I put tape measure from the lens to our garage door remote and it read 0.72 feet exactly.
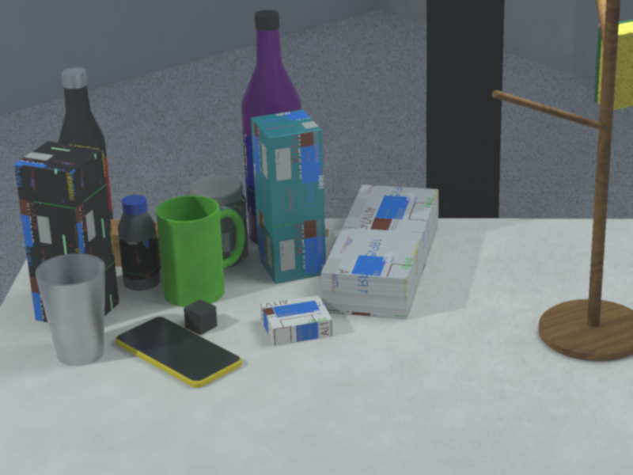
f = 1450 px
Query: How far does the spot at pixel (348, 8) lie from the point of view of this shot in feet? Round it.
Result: Approximately 18 feet
